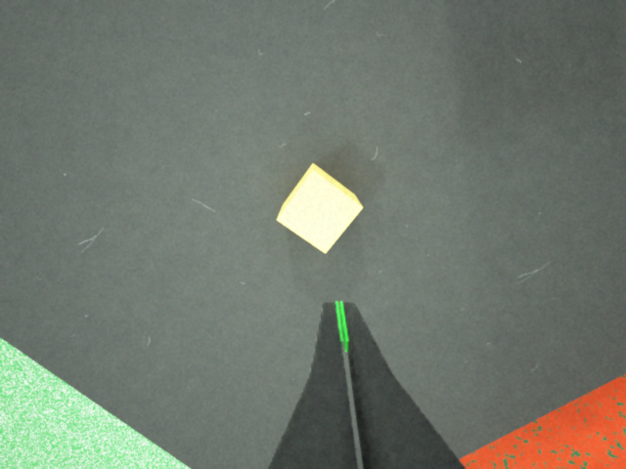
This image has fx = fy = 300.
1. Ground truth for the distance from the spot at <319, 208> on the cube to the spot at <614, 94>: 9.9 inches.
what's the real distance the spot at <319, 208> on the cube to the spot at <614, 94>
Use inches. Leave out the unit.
9.9
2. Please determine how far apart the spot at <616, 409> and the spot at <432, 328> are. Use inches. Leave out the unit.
13.9
